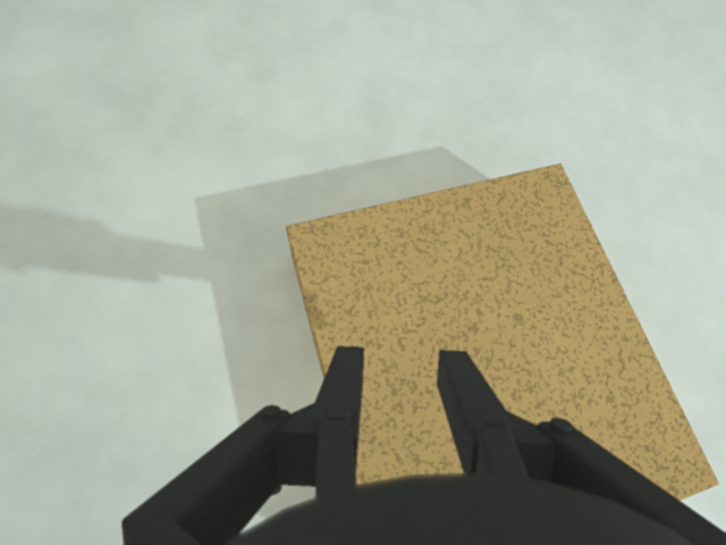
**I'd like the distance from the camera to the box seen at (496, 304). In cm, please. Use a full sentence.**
Along the camera's viewing axis, the box seen at (496, 304) is 19.5 centimetres out.

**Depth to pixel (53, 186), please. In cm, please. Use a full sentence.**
Along the camera's viewing axis, pixel (53, 186) is 24.1 centimetres out.

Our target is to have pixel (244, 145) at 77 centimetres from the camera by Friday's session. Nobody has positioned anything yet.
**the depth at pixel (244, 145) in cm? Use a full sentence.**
Pixel (244, 145) is at a depth of 26.1 centimetres.

